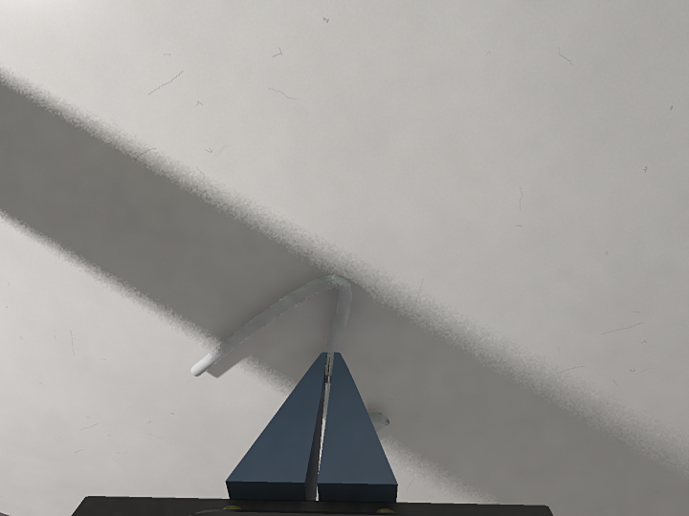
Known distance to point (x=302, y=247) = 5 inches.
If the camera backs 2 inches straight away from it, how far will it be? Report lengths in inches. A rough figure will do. 7
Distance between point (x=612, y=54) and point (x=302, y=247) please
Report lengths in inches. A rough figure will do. 5
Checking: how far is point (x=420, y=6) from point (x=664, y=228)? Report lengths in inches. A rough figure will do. 5
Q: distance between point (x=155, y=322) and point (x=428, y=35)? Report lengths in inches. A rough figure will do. 7
